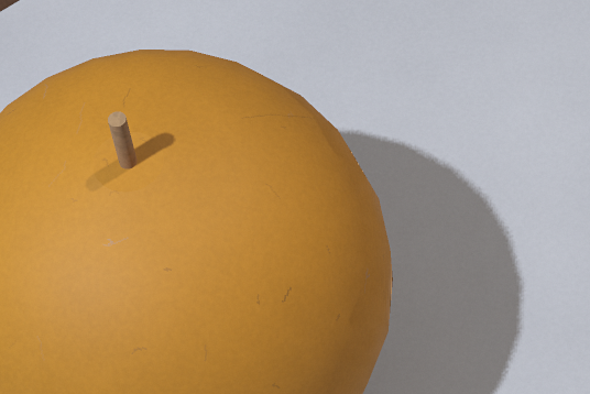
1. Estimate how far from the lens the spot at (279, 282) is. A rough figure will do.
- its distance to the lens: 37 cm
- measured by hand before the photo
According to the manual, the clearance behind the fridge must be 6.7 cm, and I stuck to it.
37 cm
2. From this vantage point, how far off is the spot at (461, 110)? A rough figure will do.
47 cm
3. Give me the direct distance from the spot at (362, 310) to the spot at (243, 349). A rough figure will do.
3 cm
